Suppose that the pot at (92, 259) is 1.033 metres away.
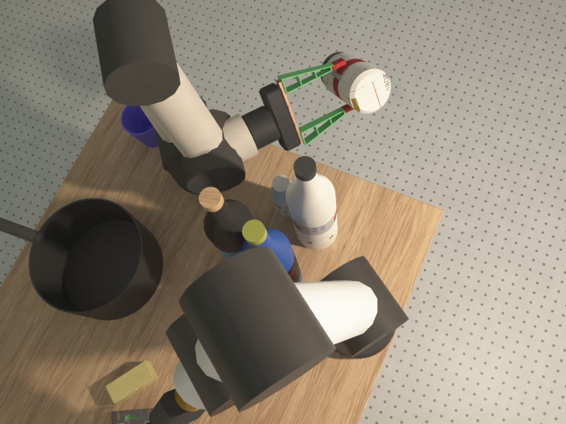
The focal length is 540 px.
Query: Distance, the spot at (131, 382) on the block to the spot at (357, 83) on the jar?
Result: Roughly 0.624 metres
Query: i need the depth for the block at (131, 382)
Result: Roughly 0.928 metres
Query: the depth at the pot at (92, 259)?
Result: 1.033 metres
